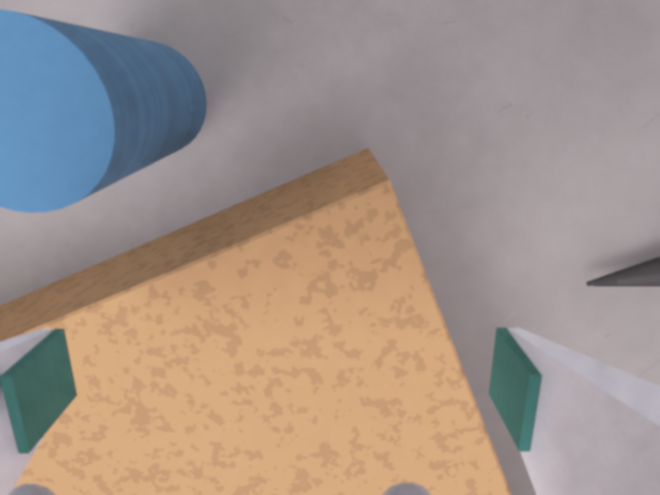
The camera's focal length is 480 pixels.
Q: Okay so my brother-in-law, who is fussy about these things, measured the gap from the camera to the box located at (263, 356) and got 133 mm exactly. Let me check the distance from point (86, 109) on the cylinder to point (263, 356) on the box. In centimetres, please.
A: 7.6
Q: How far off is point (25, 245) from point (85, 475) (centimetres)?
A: 9
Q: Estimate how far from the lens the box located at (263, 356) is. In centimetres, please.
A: 13.3
